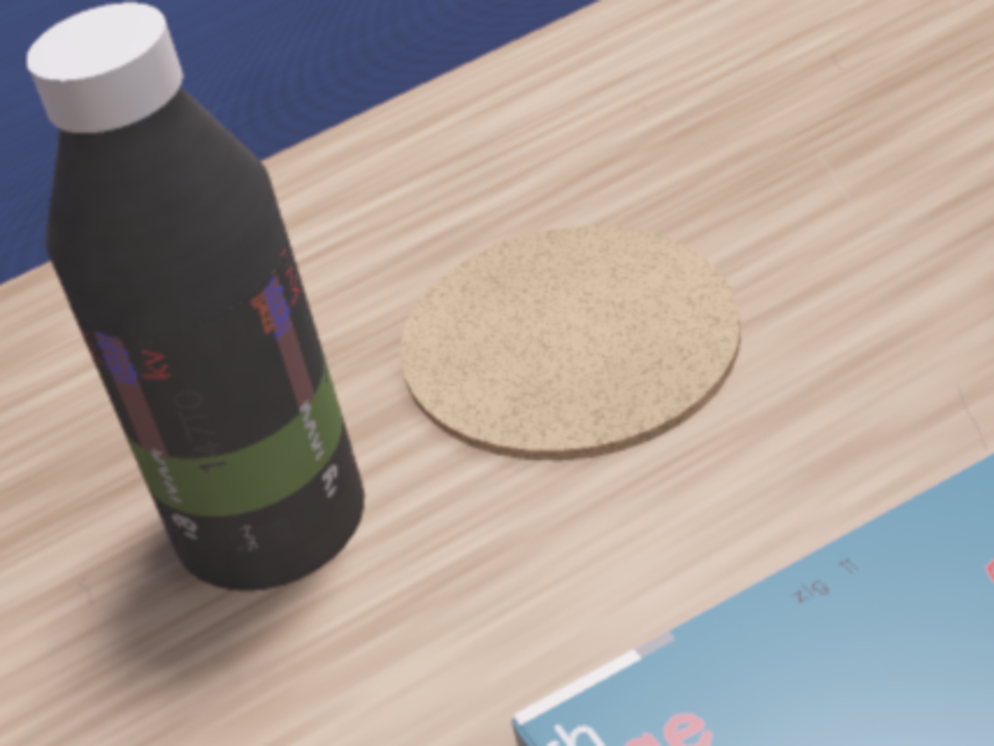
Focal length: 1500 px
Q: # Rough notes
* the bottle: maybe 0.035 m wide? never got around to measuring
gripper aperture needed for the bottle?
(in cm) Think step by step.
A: Depth: about 34.0 cm
Opposite edges: (81, 333), (295, 261)
Apparent size = sqrt((295 - 81)^2 + (333 - 261)^2) = 226 px
Actual size = depth * apparent size / focal length = 34.0 * 226 / 1500 = 5.1 cm
